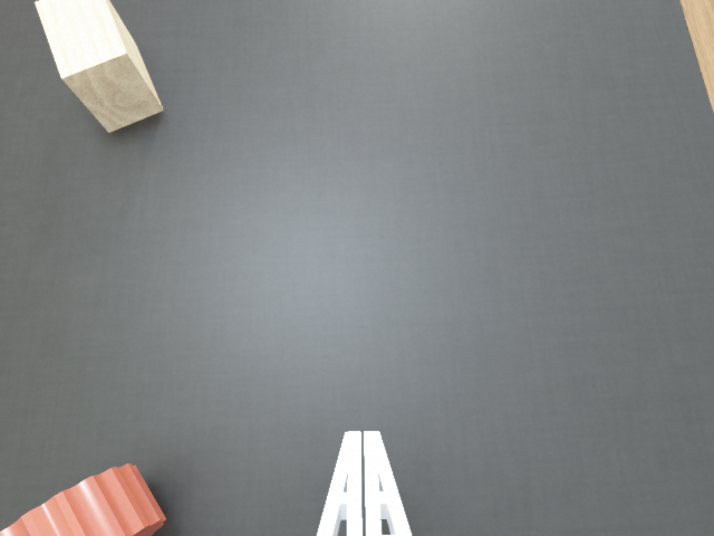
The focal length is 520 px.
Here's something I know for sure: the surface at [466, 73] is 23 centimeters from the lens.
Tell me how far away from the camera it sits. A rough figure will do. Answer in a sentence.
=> The depth is 23 centimeters.
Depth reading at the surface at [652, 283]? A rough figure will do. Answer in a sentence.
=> The camera is 20 centimeters from the surface at [652, 283].
